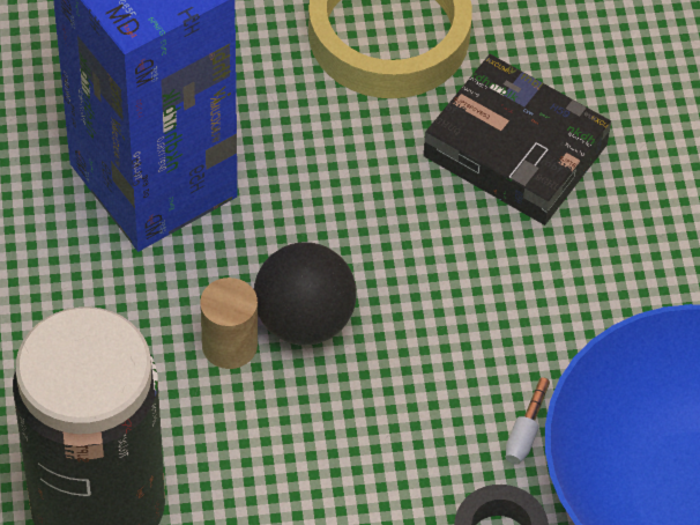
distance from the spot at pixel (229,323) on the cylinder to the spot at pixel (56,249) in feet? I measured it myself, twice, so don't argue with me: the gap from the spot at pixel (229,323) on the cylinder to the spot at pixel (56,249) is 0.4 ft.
0.4 ft
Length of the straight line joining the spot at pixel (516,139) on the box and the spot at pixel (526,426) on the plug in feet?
0.5 ft
